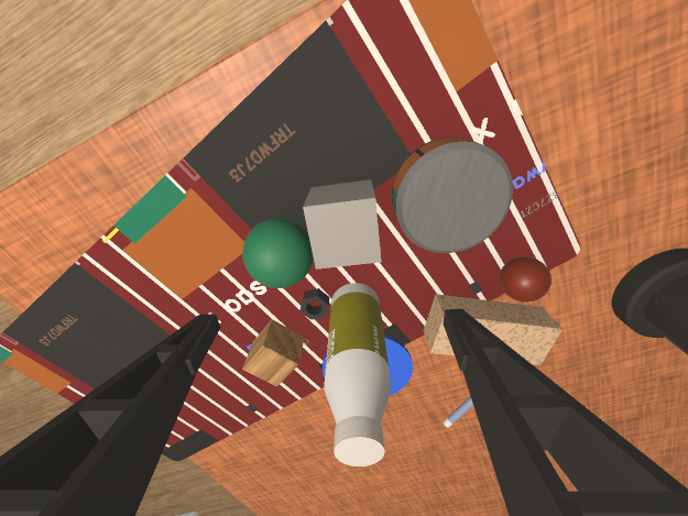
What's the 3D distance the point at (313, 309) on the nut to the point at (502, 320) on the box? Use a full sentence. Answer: Taking depth into account, the point at (313, 309) on the nut and the point at (502, 320) on the box are 0.177 metres apart.
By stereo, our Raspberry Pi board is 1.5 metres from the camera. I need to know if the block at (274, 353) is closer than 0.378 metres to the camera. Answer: yep
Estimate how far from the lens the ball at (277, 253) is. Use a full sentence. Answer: The distance from the camera to the ball at (277, 253) is 0.225 metres.
